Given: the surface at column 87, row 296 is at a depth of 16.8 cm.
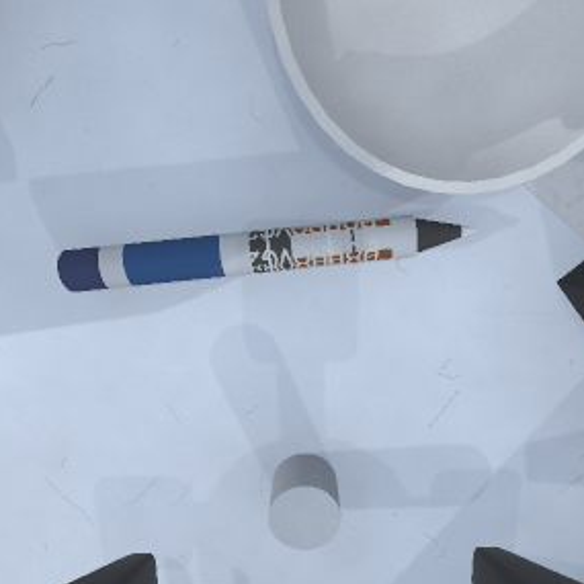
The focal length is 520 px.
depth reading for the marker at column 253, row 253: 15.3 cm
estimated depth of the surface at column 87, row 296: 16.8 cm
